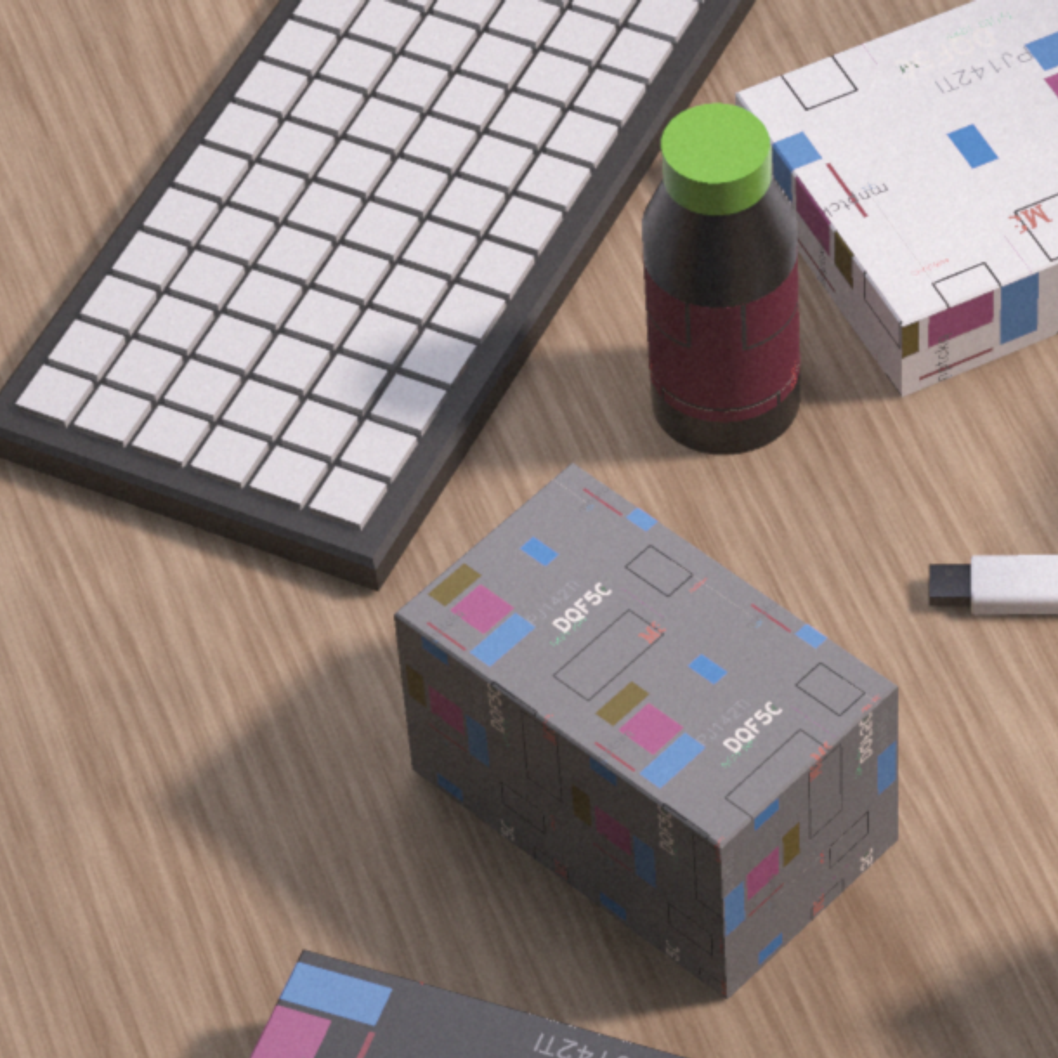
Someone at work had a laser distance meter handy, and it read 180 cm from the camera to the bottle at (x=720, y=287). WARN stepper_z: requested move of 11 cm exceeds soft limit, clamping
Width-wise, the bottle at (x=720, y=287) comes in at 5 cm.
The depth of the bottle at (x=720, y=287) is 180 cm.
